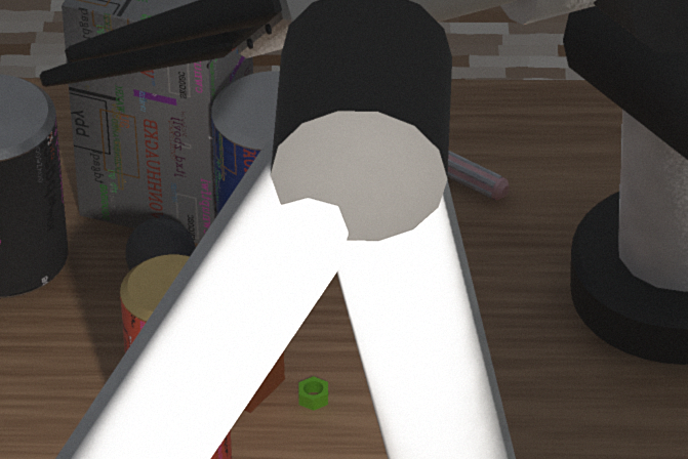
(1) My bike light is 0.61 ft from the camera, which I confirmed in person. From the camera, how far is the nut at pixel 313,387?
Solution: Around 7.3 ft
